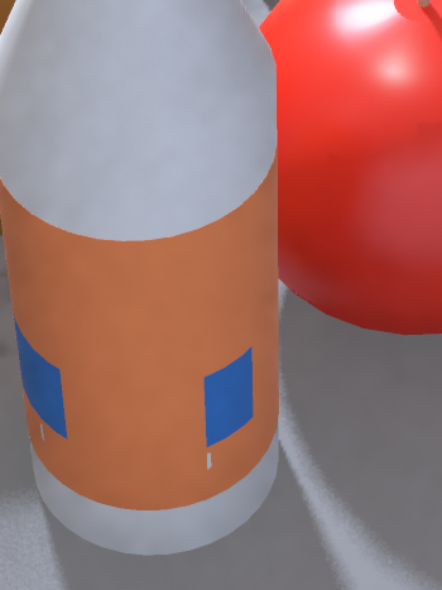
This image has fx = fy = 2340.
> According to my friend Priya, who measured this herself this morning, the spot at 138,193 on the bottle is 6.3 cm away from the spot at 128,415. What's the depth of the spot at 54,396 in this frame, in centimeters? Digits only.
47.8
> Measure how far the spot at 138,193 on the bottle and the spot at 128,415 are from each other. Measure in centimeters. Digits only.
6.3
